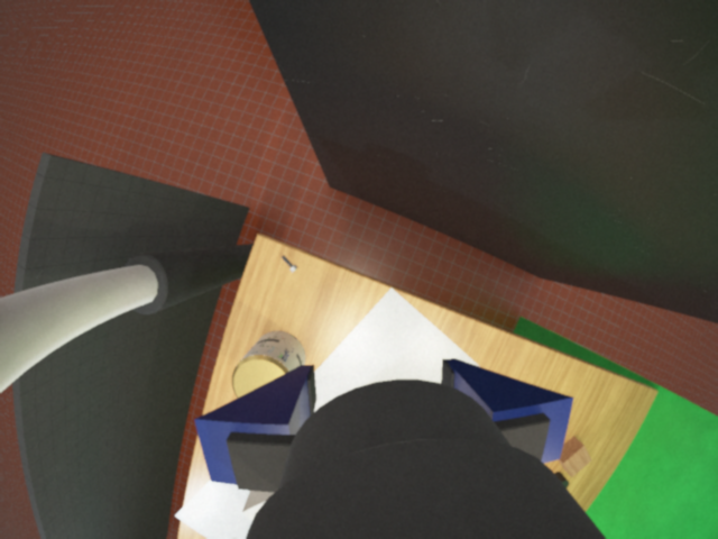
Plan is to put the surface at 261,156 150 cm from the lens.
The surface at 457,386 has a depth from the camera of 13.3 cm.
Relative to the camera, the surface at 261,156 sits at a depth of 113.1 cm.
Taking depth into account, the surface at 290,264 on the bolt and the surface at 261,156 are 82 cm apart.
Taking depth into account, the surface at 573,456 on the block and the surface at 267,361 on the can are 53.6 cm apart.
